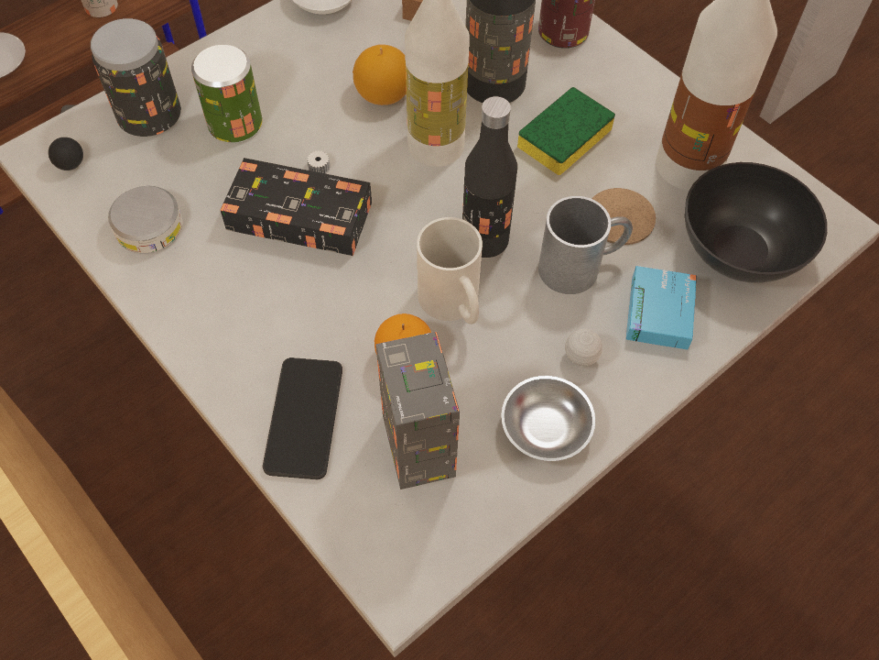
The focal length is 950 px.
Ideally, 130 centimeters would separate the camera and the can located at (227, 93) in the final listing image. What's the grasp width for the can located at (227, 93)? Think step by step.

Distance from the camera ≈ 121.4 cm
Edges: (199, 100), (255, 86)
Apparent span = √((255 − 199)² + (100 − 86)²) = 58 px
Actual span = distance from the camera × apparent span / focal length = 121.4 × 58 / 950 = 7.4 cm
